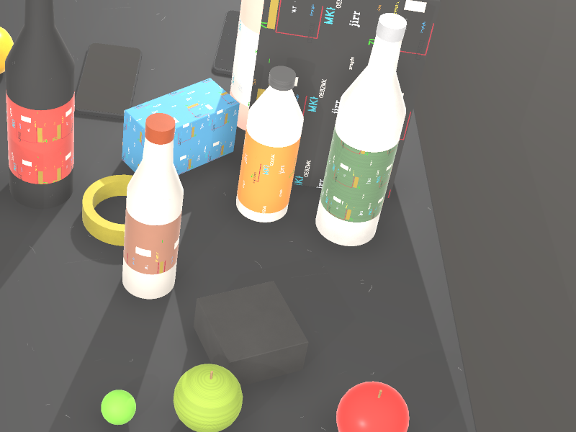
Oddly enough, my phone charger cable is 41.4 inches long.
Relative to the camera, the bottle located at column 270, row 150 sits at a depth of 53.1 inches.
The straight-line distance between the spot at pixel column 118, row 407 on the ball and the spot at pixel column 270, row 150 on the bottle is 14.2 inches.
